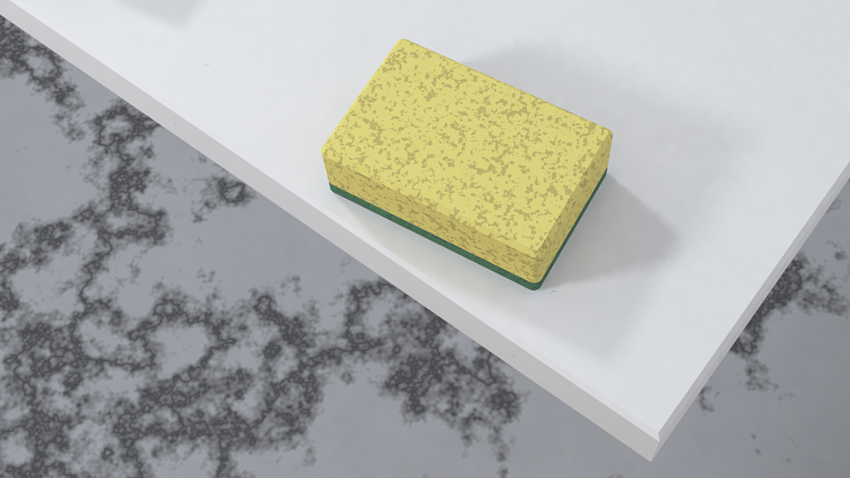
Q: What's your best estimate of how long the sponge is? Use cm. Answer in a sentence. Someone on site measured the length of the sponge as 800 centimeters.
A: About 10 centimeters, going by the photo. Is 800 centimeters a typo?
